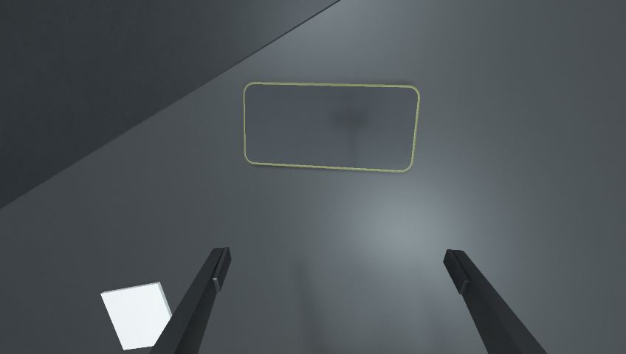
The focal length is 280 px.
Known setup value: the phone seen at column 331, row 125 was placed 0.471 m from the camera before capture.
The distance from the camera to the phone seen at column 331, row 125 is 0.471 m.
